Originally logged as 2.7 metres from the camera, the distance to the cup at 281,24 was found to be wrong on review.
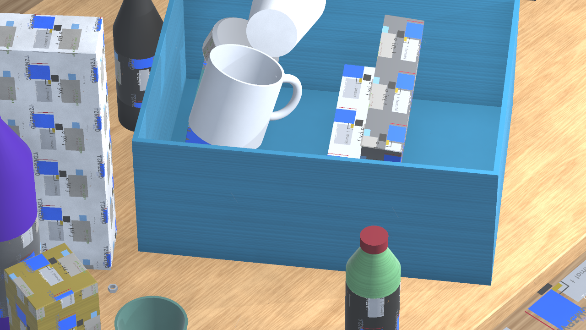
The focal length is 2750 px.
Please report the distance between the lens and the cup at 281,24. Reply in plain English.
Somewhere near 3.09 metres.
